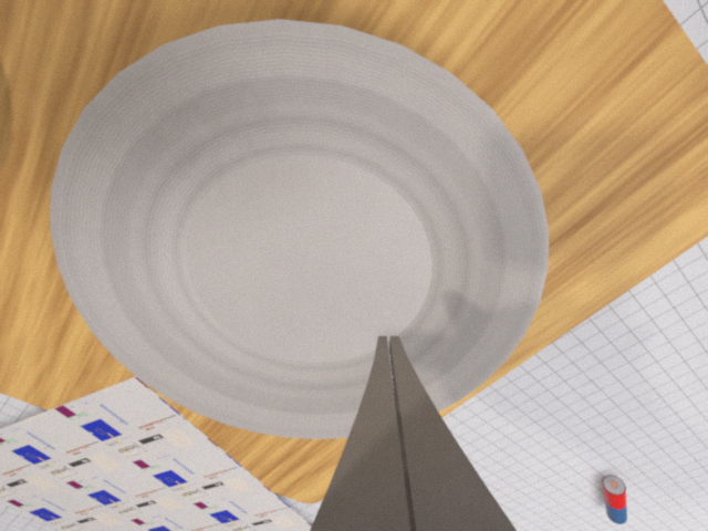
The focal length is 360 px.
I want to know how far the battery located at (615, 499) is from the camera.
Estimated at 10.6 in.
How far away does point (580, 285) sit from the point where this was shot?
Somewhere near 7 in.
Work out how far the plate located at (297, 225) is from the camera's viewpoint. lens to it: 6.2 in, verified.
The camera is 6.2 in from the plate located at (297, 225).
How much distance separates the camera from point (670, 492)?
11.4 in.
